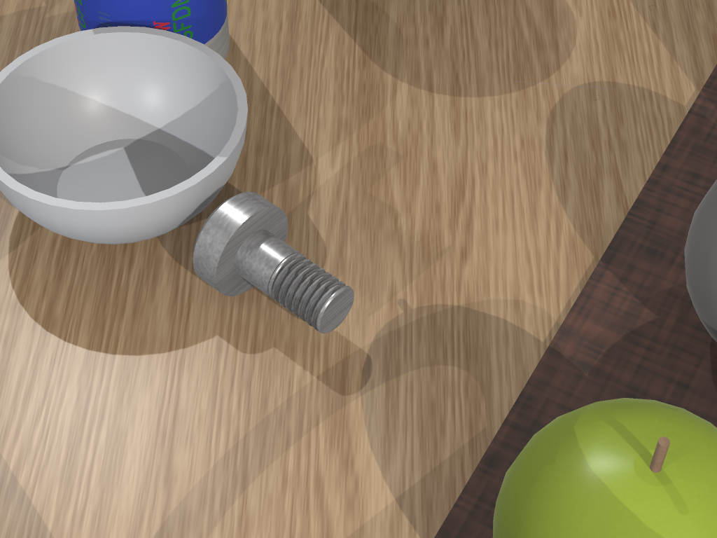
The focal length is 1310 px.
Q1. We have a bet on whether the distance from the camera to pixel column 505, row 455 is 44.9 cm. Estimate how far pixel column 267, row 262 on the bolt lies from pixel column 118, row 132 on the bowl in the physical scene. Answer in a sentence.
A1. Measured point to point, pixel column 118, row 132 on the bowl and pixel column 267, row 262 on the bolt are 9 cm apart.

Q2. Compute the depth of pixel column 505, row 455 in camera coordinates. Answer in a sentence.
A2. Pixel column 505, row 455 sits 35.7 cm from the camera.

